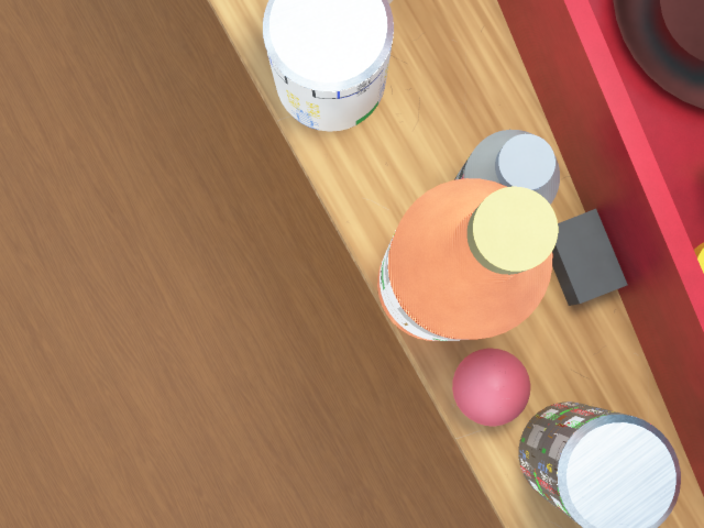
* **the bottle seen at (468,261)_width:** 76 millimeters
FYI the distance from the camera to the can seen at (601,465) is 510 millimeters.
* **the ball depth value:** 586 millimeters
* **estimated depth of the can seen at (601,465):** 510 millimeters
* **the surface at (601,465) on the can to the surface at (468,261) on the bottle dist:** 194 millimeters
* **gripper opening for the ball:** 47 millimeters
